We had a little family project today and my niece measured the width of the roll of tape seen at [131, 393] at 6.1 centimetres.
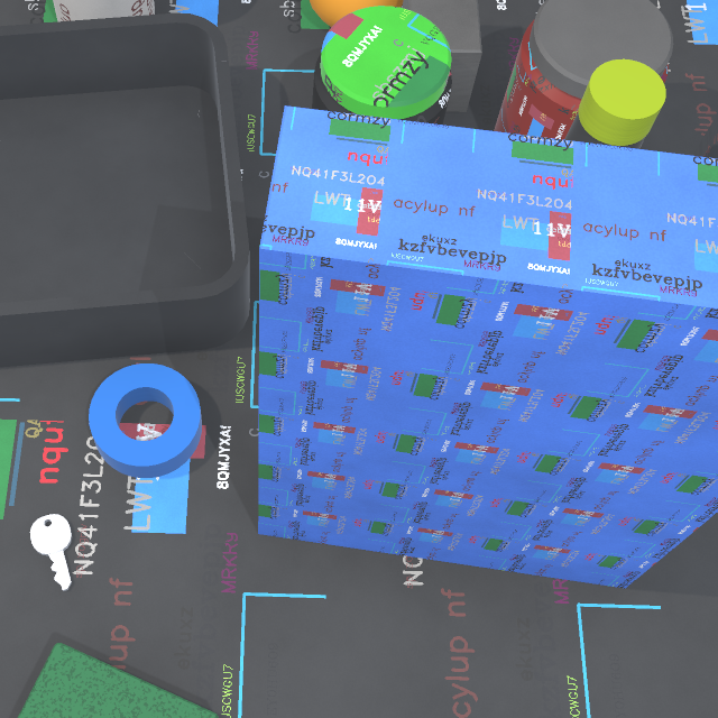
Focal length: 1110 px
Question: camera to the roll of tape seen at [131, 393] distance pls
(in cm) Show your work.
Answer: Real size ~ 6.1 cm (from the question)
Edge pixels: (89, 420), (201, 420)
Size in pixels = 201 - 89 = 112 px
Distance = focal length * real size / size in pixels = 1110 * 6.1 / 112 = 60.5 cm
